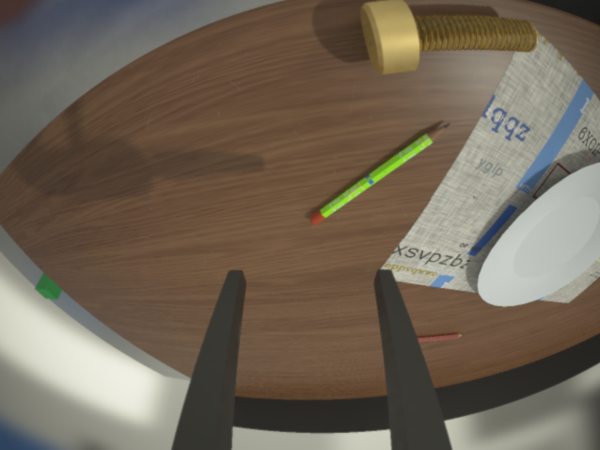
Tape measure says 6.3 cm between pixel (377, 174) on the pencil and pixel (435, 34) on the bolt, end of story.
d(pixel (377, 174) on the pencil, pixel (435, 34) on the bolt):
6.3 cm
